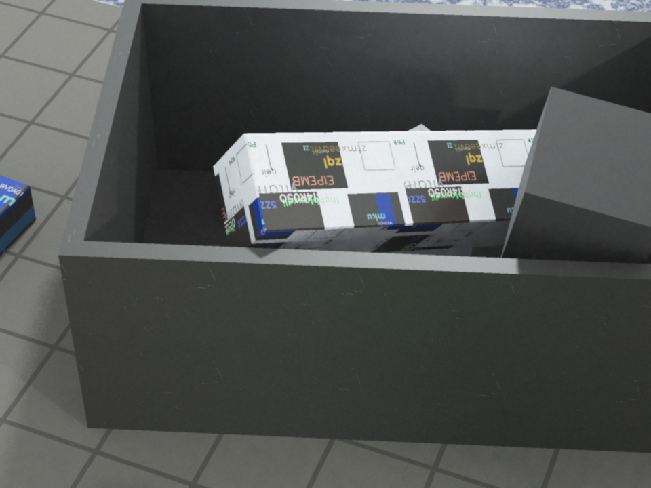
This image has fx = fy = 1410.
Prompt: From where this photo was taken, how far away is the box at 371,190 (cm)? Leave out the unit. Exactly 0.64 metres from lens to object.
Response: 64

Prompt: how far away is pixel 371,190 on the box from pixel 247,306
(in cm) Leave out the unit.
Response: 7.8

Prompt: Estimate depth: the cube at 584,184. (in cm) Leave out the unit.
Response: 60.7

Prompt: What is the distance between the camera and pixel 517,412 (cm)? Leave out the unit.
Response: 66.7

